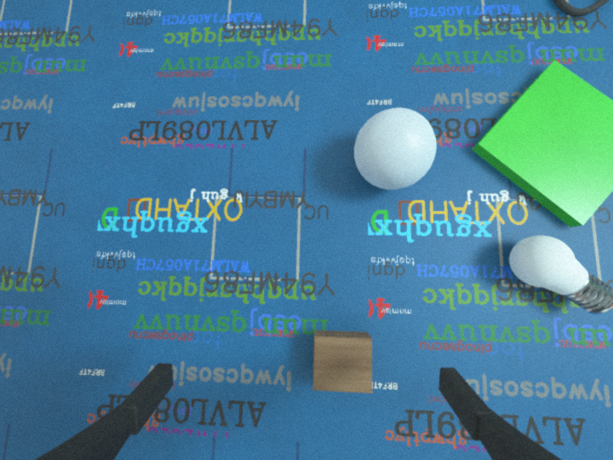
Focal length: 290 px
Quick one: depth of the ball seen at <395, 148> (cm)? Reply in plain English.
I'd say 13.9 centimeters.

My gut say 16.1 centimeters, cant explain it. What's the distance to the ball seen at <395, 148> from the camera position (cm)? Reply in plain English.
Approximately 13.9 centimeters.

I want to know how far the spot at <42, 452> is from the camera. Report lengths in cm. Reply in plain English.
Roughly 16.8 centimeters.

